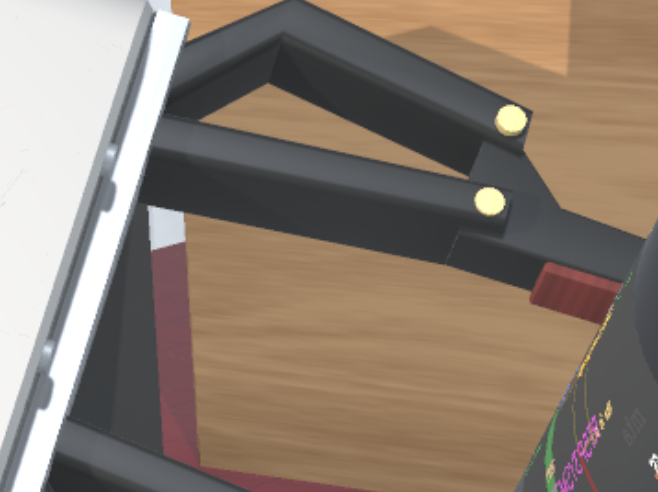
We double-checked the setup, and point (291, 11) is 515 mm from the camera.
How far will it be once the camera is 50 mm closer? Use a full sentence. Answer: That would be 465 mm.
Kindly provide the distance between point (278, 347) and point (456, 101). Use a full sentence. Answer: The Euclidean distance from point (278, 347) to point (456, 101) measures 701 mm.
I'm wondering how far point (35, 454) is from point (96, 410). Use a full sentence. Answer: Point (96, 410) and point (35, 454) are 352 mm apart.
